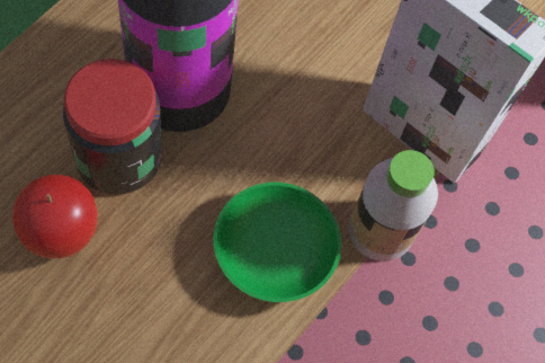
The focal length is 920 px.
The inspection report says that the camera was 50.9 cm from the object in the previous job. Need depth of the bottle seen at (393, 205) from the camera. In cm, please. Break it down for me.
Physical span ≈ 4.9 cm
Endpoints: (362, 189), (425, 220)
Apparent span = √((425 − 362)² + (220 − 189)²) = 70 px
Depth = focal length × physical span ÷ apparent span = 920 × 4.9 ÷ 70 = 64.4 cm
